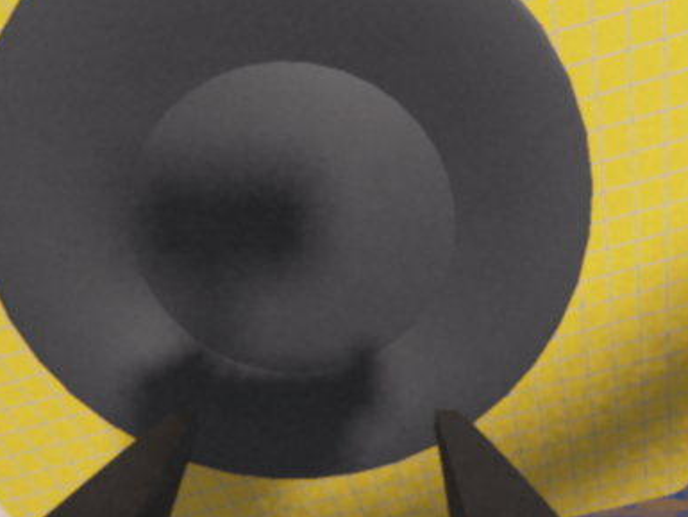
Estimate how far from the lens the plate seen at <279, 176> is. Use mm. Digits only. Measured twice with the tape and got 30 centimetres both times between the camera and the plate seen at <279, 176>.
300
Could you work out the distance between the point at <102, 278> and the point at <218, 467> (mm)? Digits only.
137
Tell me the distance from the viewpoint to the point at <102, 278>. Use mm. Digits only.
312
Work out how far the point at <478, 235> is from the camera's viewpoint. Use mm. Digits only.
311
